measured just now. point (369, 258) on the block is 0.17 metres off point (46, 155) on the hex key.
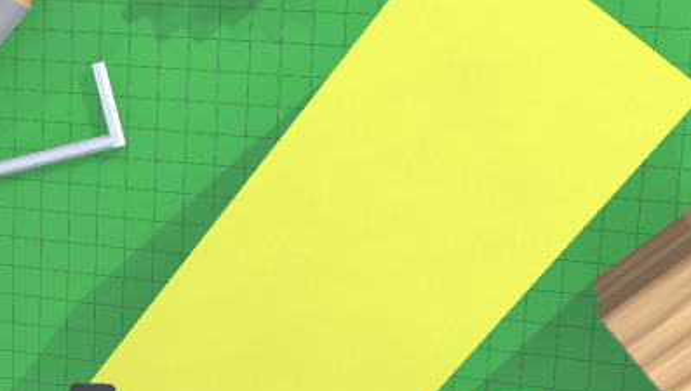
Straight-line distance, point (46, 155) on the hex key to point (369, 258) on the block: 0.17 metres.
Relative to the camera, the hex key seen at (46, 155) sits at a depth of 0.415 metres.
